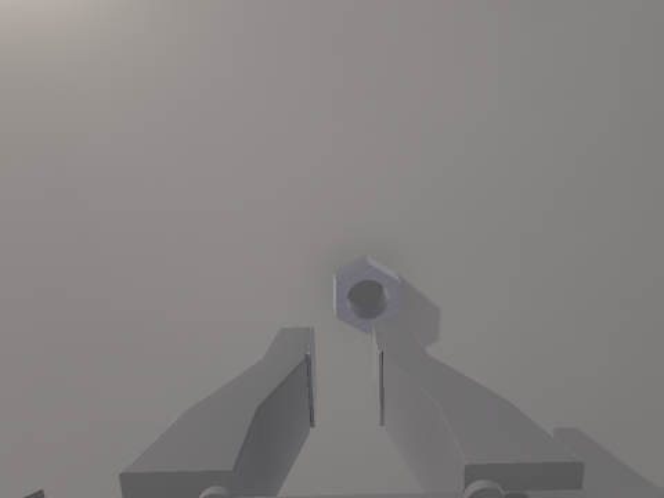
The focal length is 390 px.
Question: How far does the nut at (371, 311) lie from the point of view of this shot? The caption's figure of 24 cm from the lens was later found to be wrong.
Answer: approx. 16.4 cm

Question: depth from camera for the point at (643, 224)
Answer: approx. 16.5 cm

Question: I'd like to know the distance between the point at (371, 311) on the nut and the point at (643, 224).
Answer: approx. 12 cm

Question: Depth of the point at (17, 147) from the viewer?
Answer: approx. 15.2 cm

